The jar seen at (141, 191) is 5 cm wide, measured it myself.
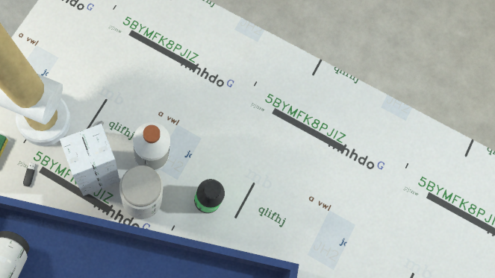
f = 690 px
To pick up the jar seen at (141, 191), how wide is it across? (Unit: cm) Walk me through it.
Actual span: about 5.0 cm (from the question)
Answer: 5.0 cm
